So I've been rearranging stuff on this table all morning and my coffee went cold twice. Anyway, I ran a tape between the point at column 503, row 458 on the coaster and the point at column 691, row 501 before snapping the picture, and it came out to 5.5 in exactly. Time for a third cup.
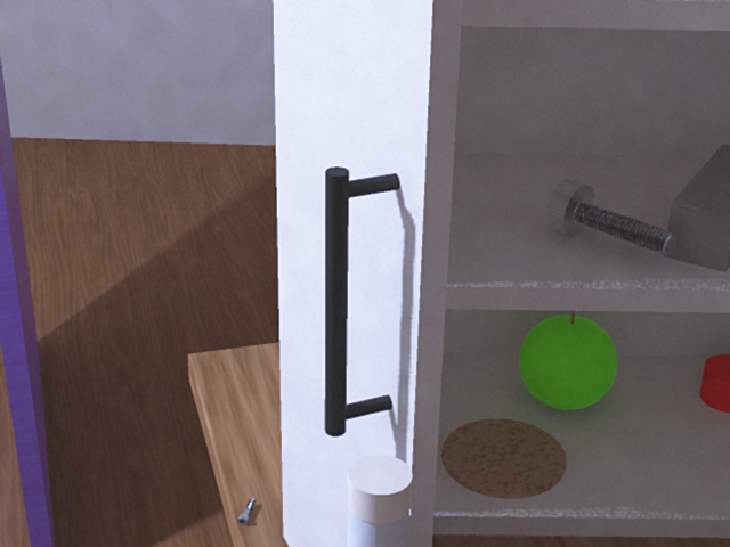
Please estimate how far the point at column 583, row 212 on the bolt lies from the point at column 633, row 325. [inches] Approximately 9.8 in.
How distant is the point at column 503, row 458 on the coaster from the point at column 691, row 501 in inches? 5.5 in.
